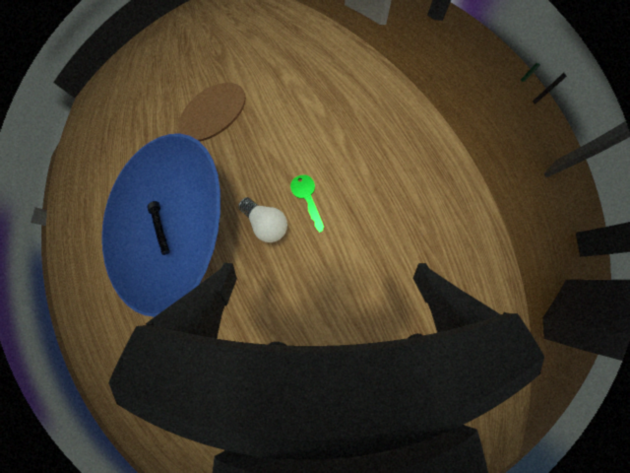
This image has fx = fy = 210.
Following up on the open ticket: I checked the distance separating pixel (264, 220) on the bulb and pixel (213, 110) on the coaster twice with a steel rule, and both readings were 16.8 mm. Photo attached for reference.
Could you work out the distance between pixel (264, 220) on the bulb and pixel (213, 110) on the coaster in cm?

16.8 mm can't be right. It looks like about 16.8 cm.

